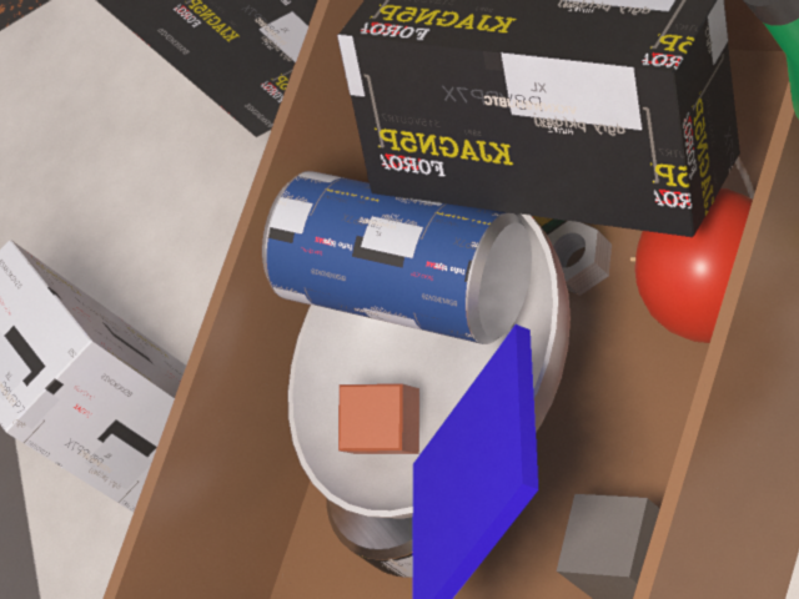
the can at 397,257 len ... 0.13 m.
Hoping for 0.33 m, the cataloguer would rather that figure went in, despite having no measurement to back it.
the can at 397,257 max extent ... 0.13 m.
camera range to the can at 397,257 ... 1.38 m.
